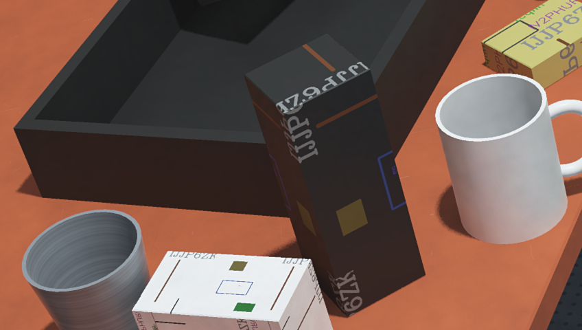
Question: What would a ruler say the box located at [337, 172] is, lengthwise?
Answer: about 0.2 metres

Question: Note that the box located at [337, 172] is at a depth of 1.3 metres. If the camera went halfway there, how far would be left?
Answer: 0.65 metres

